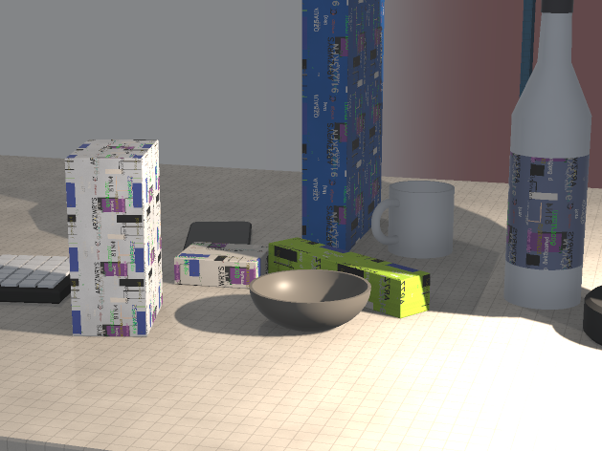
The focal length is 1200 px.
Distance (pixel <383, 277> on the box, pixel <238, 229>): 13.8 inches.
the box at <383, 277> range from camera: 45.3 inches.
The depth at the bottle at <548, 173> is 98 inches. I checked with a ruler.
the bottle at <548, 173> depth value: 98 inches.
